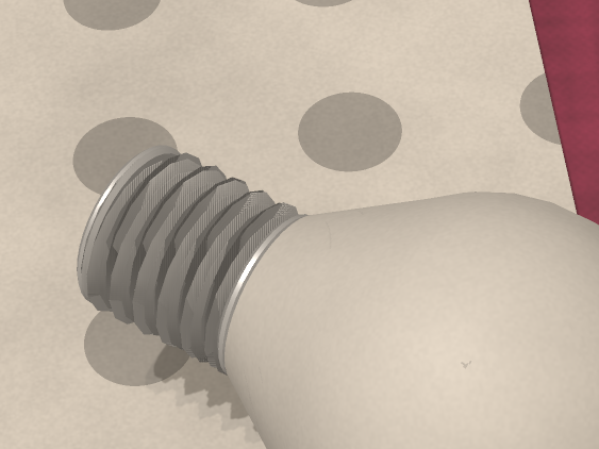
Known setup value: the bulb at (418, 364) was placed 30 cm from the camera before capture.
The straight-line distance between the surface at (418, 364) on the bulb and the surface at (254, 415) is 3.4 cm.
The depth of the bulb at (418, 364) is 30 cm.
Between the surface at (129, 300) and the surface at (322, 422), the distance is 4.6 cm.
